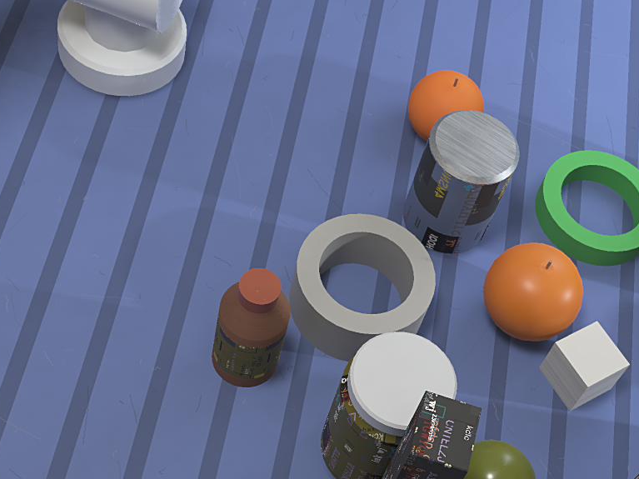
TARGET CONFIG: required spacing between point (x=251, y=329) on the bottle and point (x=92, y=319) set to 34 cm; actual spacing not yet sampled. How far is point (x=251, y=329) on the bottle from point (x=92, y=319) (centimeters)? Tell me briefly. Measured in 3D, the distance from point (x=251, y=329) on the bottle to point (x=92, y=319) is 15 cm.
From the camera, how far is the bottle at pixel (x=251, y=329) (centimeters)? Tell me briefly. In camera coordinates, the bottle at pixel (x=251, y=329) has a depth of 87.3 cm.
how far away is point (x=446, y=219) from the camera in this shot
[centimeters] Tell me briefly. Along the camera's viewing axis, point (x=446, y=219) is 99.1 cm out.
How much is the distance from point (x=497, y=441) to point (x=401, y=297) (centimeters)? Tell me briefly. The Euclidean distance from point (x=497, y=441) to point (x=401, y=297) measures 16.7 cm.
